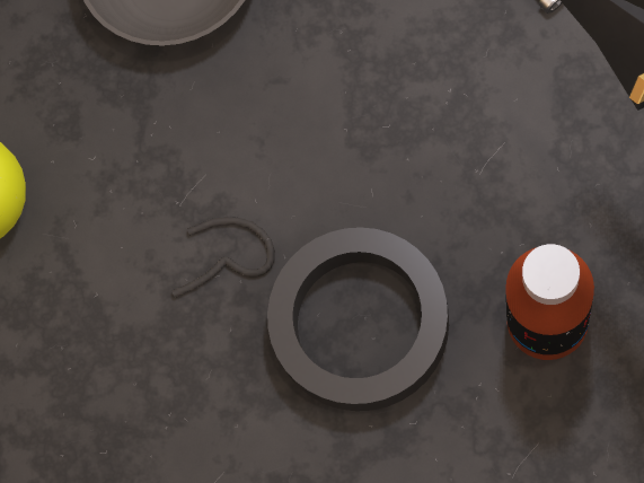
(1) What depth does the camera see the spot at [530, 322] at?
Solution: about 36.5 inches
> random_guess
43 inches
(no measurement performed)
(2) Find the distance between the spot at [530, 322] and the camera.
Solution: about 36.5 inches
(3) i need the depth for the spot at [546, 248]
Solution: about 35.6 inches
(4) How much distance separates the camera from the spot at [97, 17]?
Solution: about 41.9 inches
